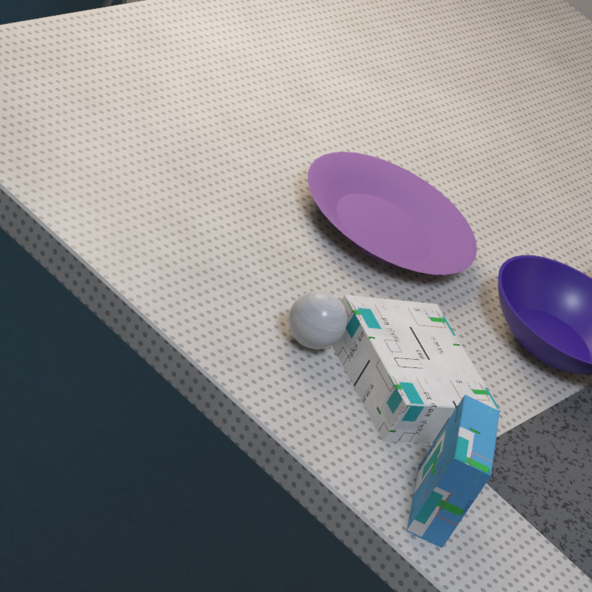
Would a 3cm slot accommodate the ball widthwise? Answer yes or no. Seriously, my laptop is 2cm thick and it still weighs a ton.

No

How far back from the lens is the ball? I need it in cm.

137

